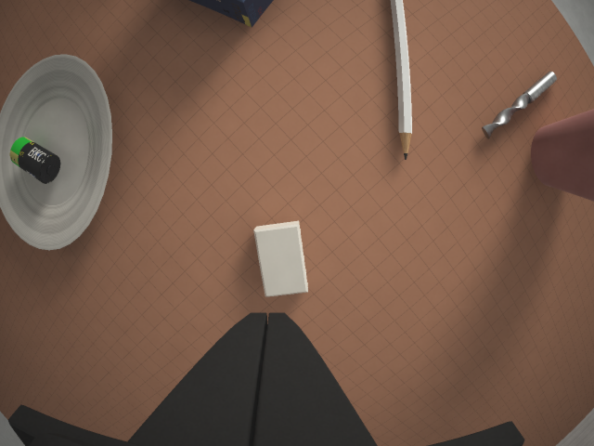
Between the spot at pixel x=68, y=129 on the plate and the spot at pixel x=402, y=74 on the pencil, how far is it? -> about 27 centimeters
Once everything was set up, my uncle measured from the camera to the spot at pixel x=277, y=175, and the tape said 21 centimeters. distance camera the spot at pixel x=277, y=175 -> 21 centimeters
